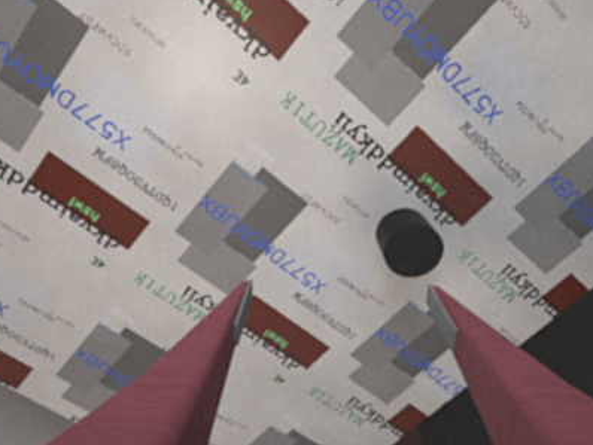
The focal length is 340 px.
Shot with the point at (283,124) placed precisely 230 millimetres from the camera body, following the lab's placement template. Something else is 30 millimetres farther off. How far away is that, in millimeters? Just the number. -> 260
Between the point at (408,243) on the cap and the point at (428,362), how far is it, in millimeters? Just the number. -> 142
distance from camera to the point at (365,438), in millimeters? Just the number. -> 354
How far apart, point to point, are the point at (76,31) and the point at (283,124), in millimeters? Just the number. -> 142
